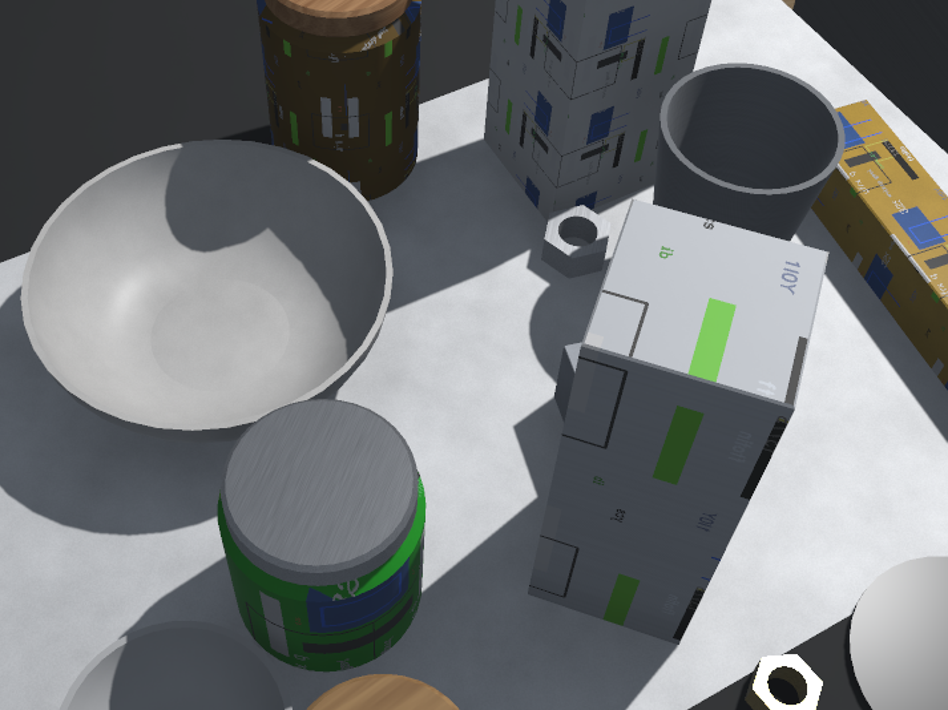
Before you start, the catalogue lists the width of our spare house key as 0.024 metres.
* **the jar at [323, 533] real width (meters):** 0.08
